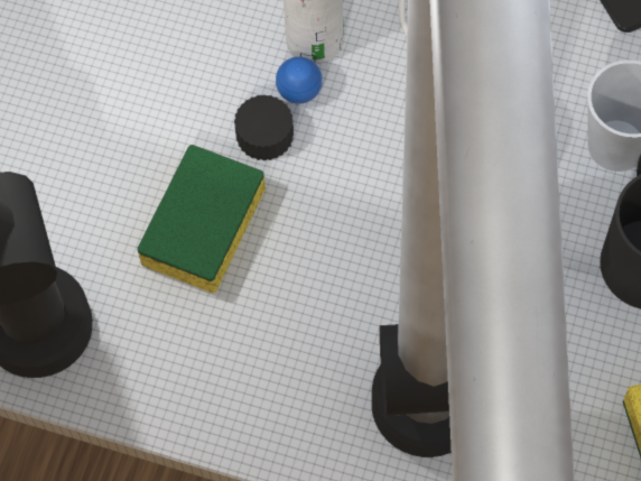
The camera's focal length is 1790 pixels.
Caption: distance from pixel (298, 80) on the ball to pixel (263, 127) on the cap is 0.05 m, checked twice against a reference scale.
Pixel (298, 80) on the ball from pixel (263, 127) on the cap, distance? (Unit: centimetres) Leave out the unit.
5

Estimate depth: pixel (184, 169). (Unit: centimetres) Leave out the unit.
149.6

